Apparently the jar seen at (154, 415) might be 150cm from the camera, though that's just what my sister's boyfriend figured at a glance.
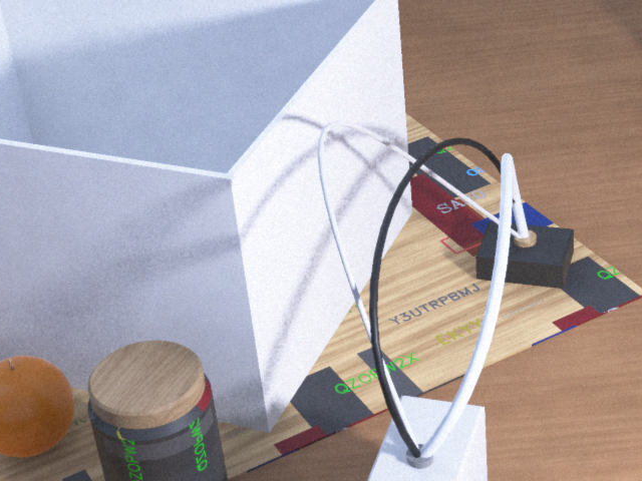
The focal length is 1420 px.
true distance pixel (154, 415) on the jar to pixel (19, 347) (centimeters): 24
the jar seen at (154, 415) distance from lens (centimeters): 89.9
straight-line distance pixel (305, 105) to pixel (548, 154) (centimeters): 38.5
